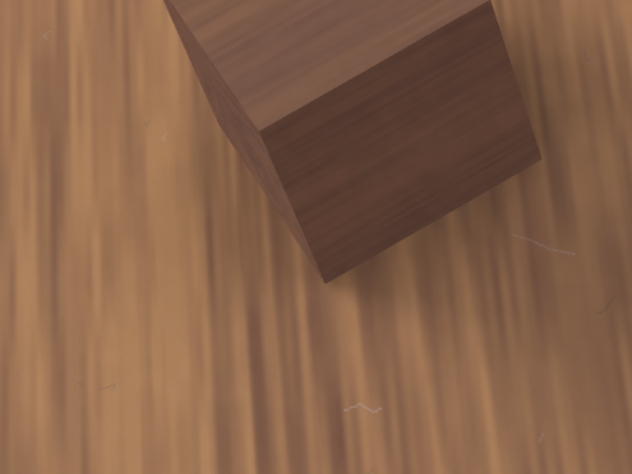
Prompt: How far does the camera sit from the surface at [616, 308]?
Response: About 55.3 cm

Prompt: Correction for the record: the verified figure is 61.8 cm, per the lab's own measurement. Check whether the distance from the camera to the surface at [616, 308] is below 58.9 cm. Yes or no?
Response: No

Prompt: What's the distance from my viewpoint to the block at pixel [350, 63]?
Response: About 60.3 cm

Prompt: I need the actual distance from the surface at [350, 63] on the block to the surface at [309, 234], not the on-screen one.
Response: About 4.2 cm

